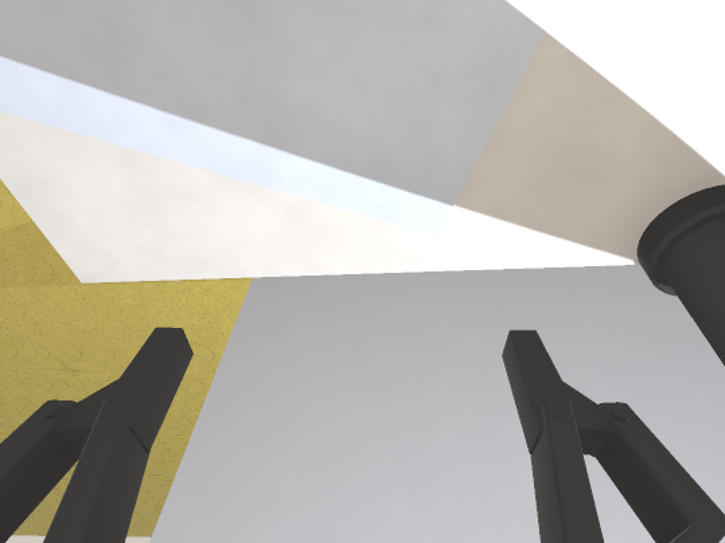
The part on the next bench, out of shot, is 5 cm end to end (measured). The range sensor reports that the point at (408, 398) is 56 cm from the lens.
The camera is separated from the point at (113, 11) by 22 cm.
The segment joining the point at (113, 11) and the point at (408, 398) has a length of 50 cm.
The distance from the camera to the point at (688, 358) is 55 cm.
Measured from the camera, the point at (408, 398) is 56 cm away.
